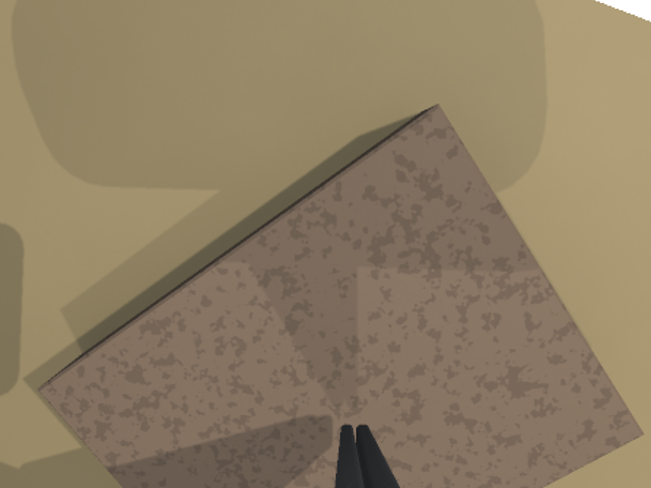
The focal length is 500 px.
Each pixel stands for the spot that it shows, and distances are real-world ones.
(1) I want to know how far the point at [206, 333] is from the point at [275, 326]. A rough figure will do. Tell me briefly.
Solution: 2 cm or so.
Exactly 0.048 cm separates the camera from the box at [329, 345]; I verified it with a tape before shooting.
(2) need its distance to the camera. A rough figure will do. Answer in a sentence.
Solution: It looks closer to 12 cm, so I'd double-check that 0.048 cm.
